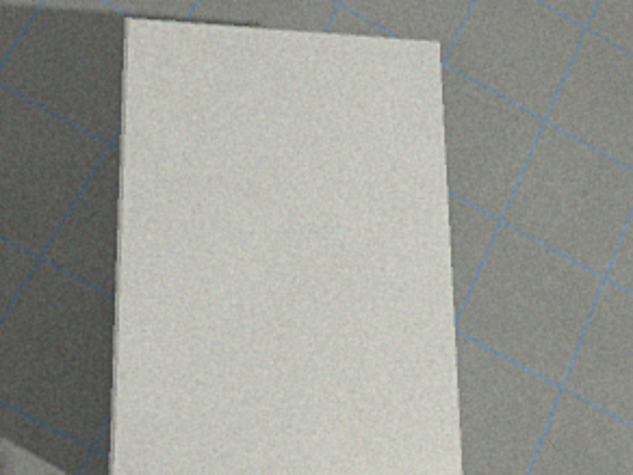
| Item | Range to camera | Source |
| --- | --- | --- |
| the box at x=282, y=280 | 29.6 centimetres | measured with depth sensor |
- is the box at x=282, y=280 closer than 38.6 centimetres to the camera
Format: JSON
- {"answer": true}
